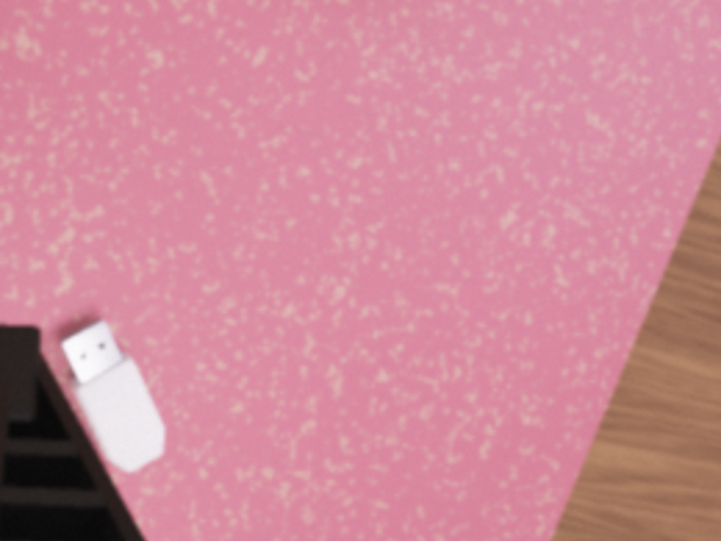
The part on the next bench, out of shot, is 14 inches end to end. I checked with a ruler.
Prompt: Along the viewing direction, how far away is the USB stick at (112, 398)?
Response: around 11.1 inches

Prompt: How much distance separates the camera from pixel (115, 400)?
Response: around 11.1 inches

